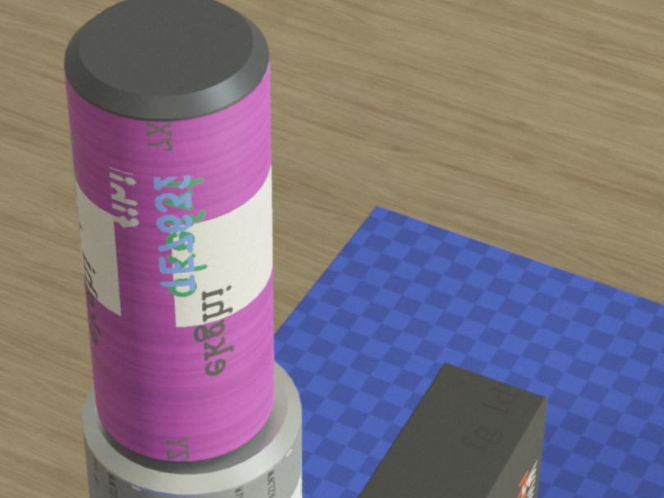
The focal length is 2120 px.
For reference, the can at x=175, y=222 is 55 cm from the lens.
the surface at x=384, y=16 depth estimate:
266 cm
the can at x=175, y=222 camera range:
55 cm
